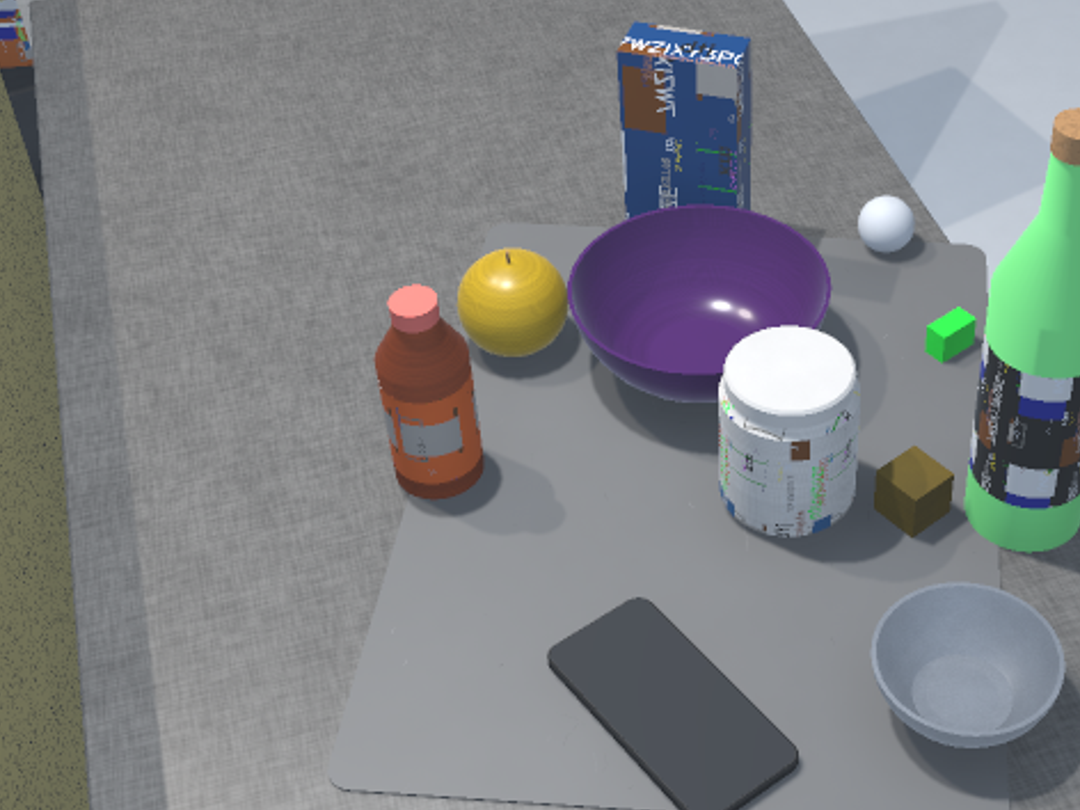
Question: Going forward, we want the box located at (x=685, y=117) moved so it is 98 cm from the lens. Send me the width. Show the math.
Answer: Distance from the camera ≈ 124.6 cm
Endpoints: (621, 120), (749, 120)
Size in the image = 749 − 621 = 128 px
Focal length ≈ 1770 px
True size = distance from the camera × size in the image / focal length = 124.6 × 128 / 1770 = 9.0 cm
